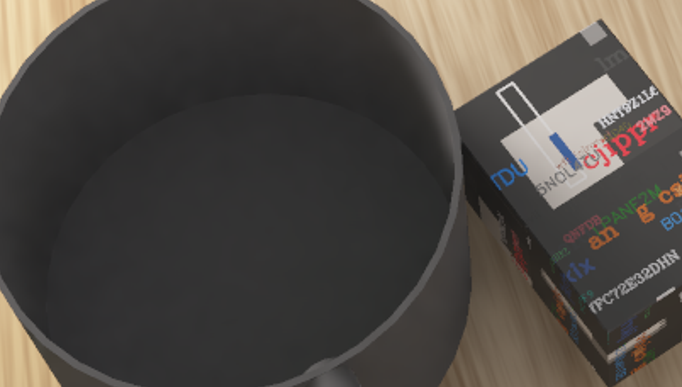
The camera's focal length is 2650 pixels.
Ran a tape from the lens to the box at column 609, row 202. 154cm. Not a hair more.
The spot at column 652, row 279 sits 152cm from the camera.
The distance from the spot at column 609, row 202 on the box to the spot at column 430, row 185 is 15cm.
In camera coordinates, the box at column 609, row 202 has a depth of 154cm.
